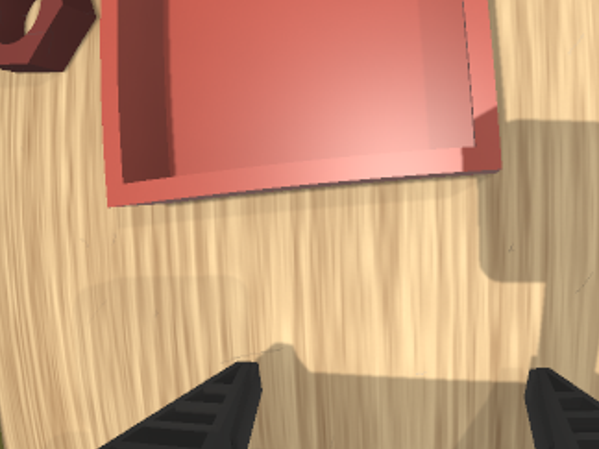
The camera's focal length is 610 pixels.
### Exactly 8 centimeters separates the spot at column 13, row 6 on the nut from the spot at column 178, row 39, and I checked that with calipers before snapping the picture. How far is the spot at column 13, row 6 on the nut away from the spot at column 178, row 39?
Between the spot at column 13, row 6 on the nut and the spot at column 178, row 39, the distance is 8 centimeters.

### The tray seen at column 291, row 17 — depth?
The camera sees the tray seen at column 291, row 17 at a depth of 20 centimeters.

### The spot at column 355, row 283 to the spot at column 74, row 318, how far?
The direct distance between the spot at column 355, row 283 and the spot at column 74, row 318 works out to 12 centimeters.

